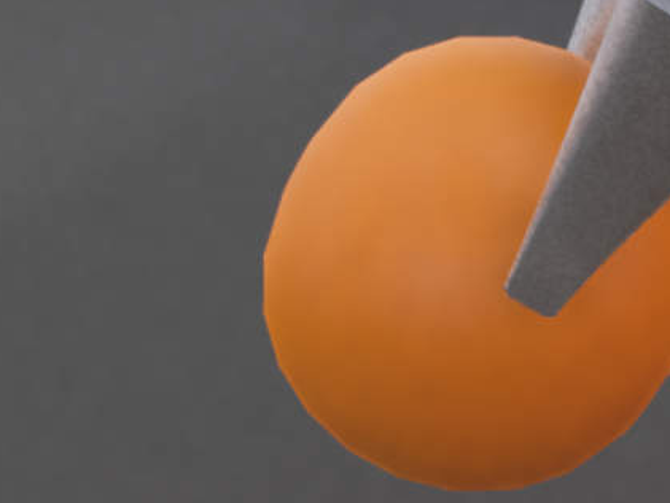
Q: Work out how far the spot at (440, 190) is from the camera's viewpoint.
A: roughly 9.2 inches
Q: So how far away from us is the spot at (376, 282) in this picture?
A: roughly 9.3 inches
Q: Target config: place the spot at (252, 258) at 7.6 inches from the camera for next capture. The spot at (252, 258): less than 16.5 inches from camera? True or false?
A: false
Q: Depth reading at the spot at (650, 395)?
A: roughly 10 inches
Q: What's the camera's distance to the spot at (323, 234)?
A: roughly 9.6 inches
